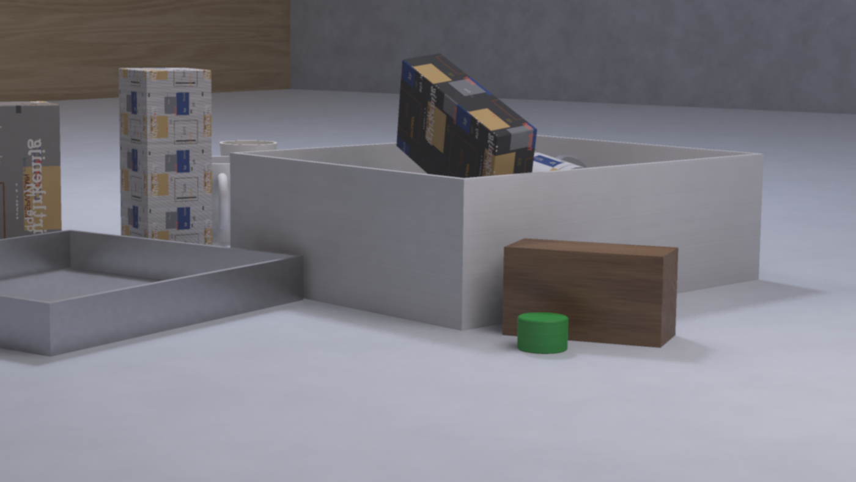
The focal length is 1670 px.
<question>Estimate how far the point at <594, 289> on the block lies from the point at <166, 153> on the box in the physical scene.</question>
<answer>1.9 ft</answer>
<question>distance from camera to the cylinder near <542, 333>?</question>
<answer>4 ft</answer>
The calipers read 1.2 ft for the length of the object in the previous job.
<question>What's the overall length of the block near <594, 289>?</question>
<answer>0.4 ft</answer>
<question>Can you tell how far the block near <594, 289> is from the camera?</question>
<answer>4.2 ft</answer>
